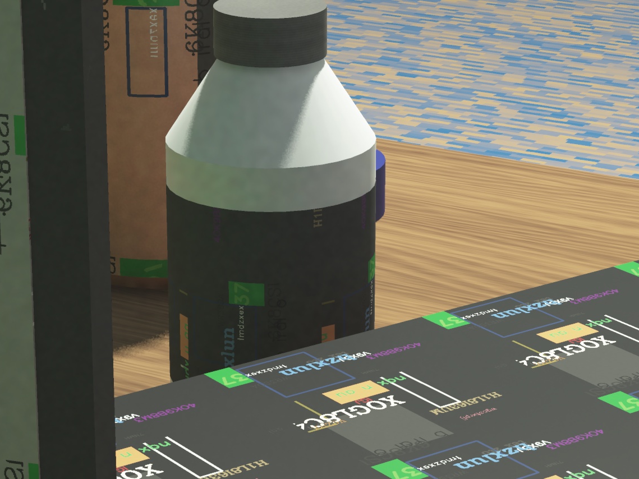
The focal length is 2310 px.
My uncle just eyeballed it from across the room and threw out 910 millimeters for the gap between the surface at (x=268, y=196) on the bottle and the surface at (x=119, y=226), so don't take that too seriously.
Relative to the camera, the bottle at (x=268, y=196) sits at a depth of 594 millimeters.
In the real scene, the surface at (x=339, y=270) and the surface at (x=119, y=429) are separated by 124 millimeters, point to point.
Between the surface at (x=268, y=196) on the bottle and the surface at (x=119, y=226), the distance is 150 millimeters.
